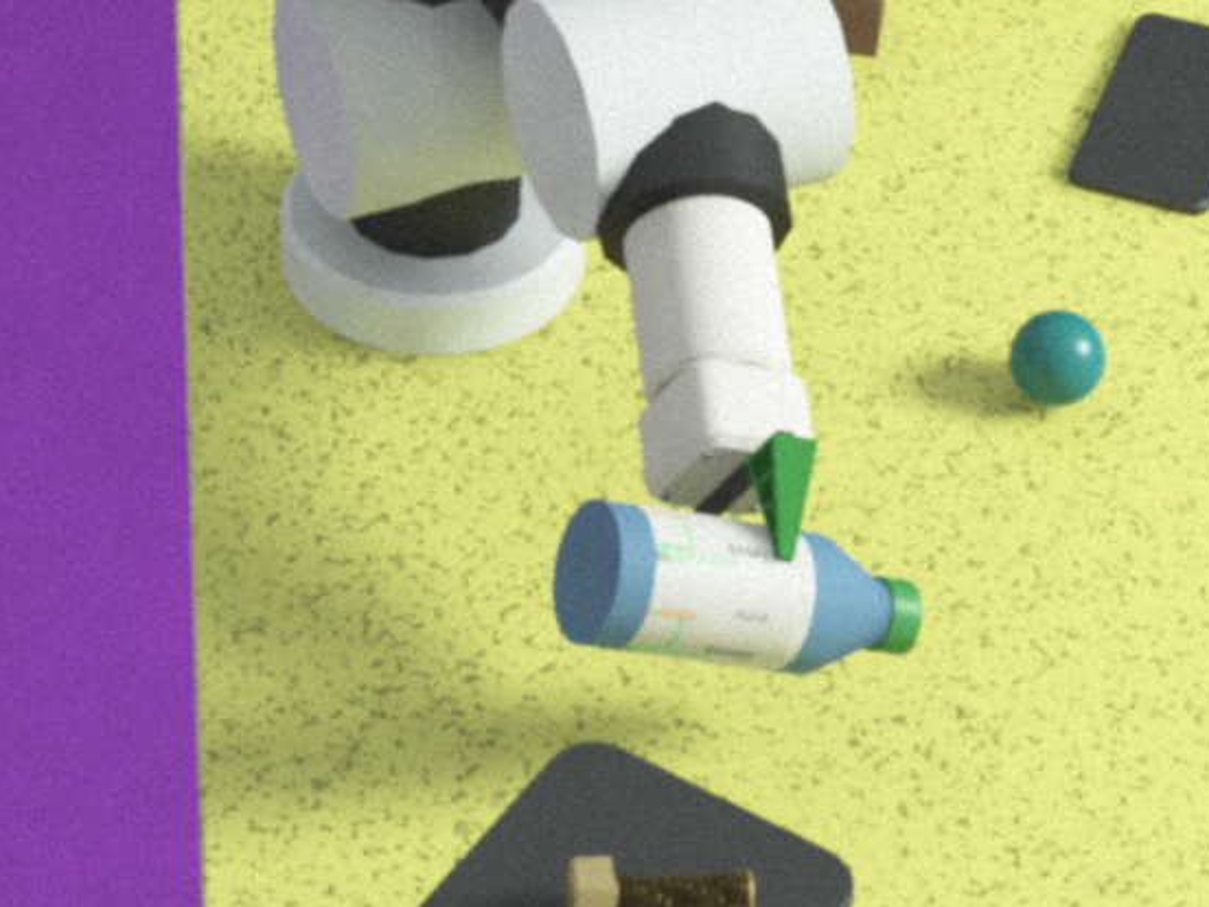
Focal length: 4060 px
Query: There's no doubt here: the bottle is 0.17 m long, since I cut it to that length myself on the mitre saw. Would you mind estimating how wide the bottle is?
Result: 0.06 m
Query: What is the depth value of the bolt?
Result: 1.58 m
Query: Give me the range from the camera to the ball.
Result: 2.03 m
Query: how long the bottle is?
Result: 0.17 m
